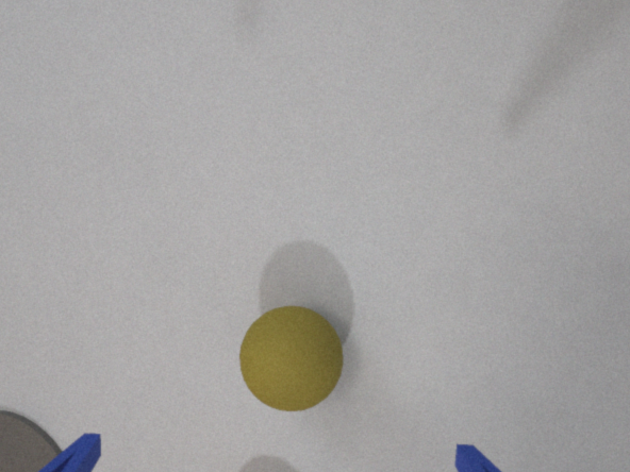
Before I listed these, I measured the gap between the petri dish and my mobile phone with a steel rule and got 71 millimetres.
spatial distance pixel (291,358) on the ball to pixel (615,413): 126 millimetres.
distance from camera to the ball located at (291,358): 206 millimetres.
